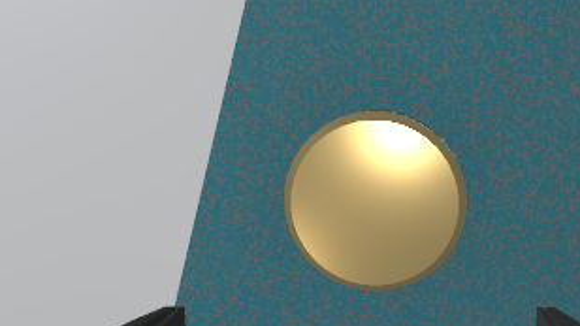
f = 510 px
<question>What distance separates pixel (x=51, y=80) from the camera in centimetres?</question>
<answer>29.7cm</answer>
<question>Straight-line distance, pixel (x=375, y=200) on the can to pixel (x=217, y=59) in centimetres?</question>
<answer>10.9cm</answer>
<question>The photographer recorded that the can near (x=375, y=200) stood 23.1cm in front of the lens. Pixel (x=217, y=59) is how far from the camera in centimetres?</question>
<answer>27.7cm</answer>
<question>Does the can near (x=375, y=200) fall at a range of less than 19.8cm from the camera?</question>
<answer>nope</answer>
